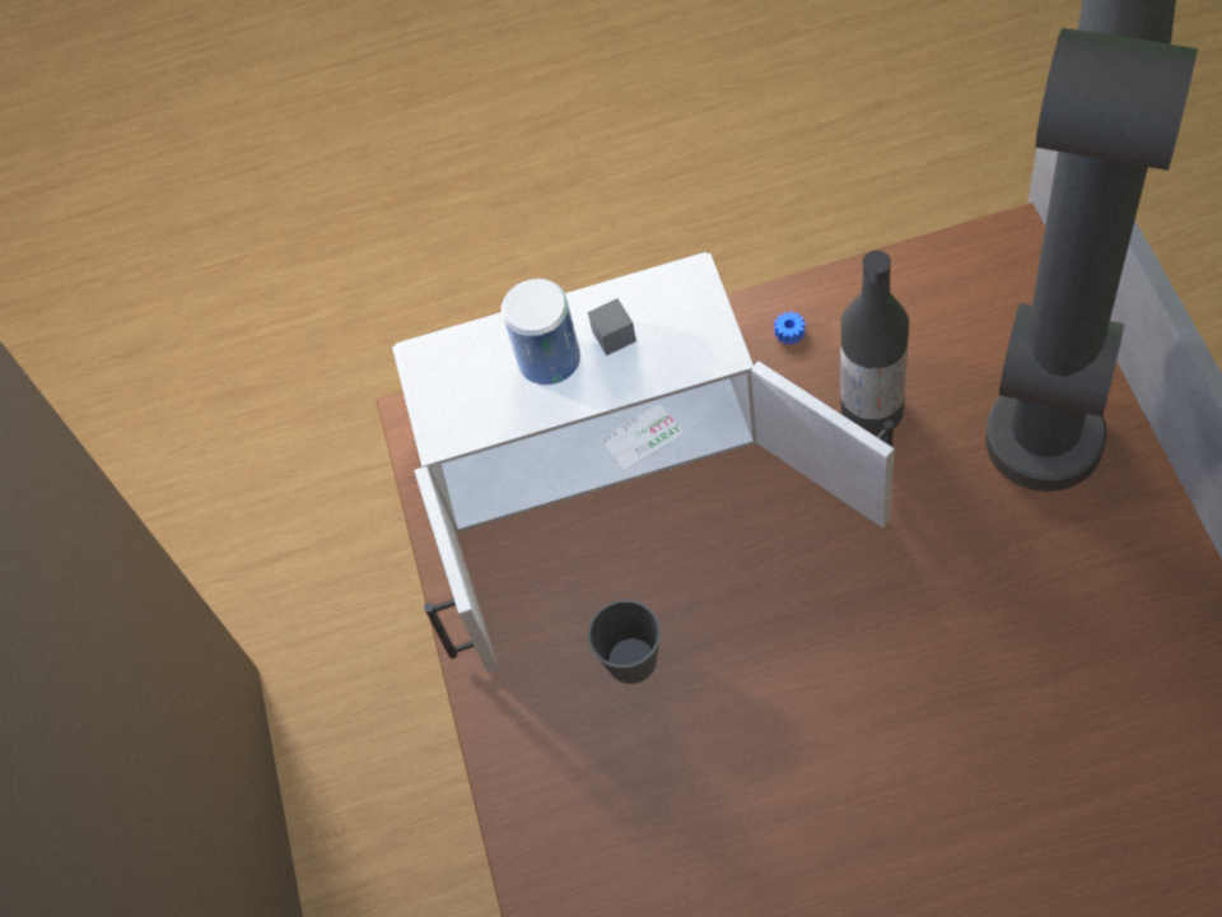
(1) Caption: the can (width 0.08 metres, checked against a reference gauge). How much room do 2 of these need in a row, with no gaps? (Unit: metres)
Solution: 0.16 metres
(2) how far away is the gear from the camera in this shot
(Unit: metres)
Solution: About 2.34 metres
